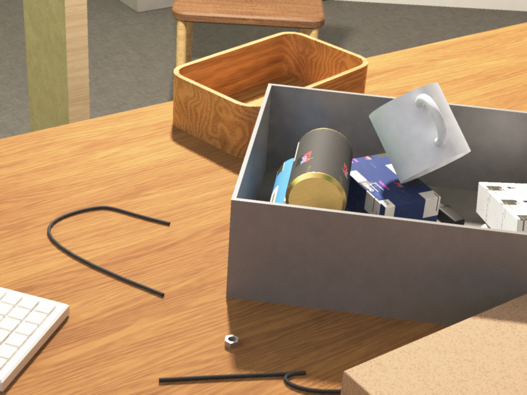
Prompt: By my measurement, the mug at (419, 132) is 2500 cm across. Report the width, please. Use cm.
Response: About 8.5 cm, going by the photo. Is 2500 cm a typo?

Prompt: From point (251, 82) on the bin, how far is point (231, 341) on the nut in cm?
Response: ~62.6 cm

